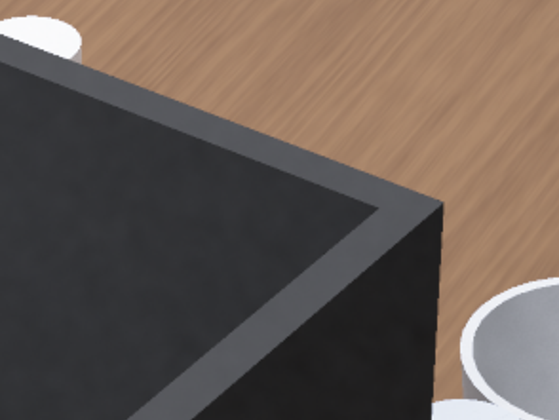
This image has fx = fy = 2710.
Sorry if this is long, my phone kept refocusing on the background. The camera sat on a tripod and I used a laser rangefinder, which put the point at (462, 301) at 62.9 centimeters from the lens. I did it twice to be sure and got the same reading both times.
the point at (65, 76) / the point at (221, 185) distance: 3.1 centimeters.
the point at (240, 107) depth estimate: 69.8 centimeters.
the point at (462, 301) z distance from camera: 62.9 centimeters.
